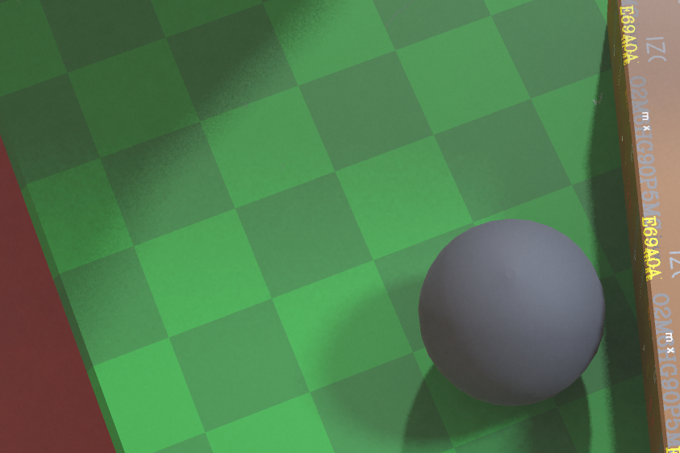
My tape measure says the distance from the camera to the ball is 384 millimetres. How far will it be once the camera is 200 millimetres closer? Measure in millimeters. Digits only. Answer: 184
